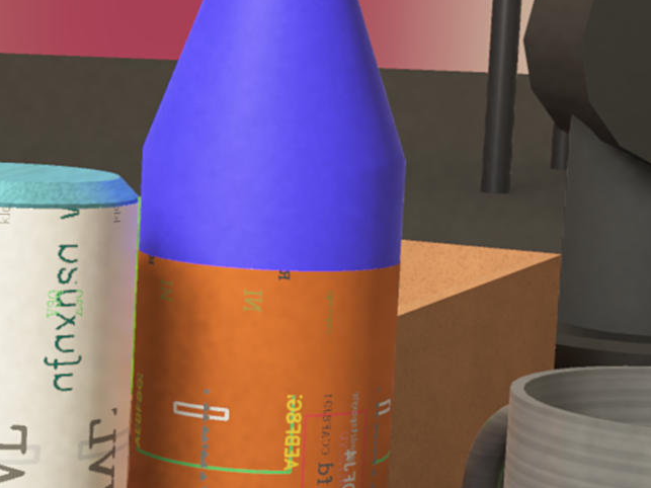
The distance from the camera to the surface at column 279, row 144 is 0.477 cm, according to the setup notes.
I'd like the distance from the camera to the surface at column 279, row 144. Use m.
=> I think there's been a mix-up: it looks like 0.477 meters, not 0.477 cm.
